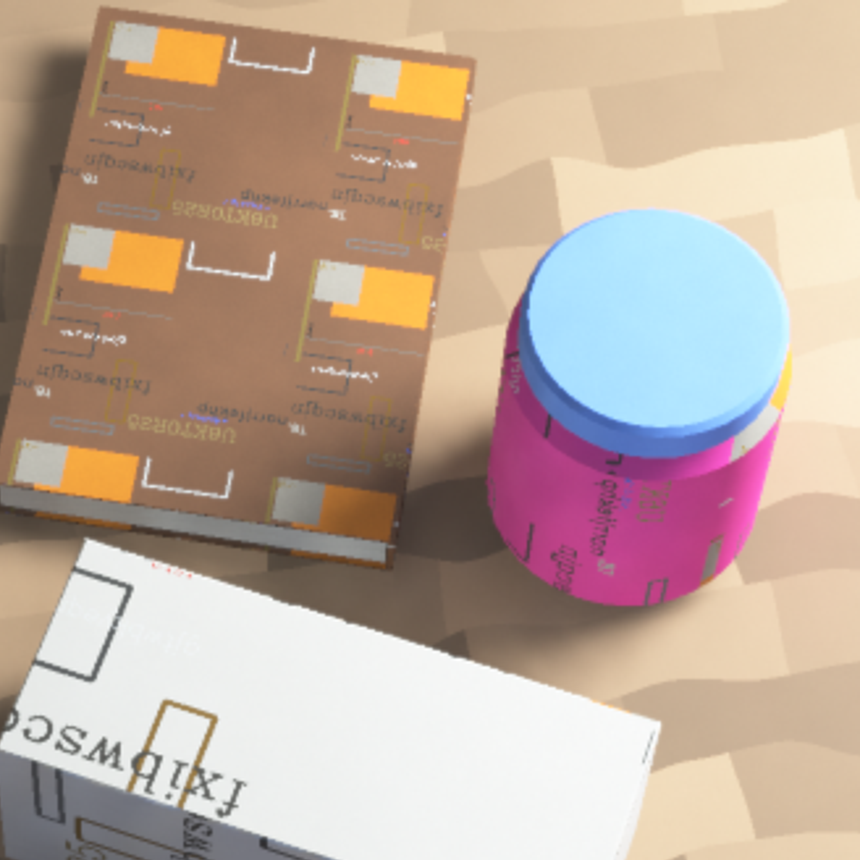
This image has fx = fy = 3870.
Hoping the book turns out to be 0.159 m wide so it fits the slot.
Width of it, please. about 0.117 m
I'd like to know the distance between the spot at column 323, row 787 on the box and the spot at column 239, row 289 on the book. about 0.195 m
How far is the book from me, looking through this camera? about 1.141 m
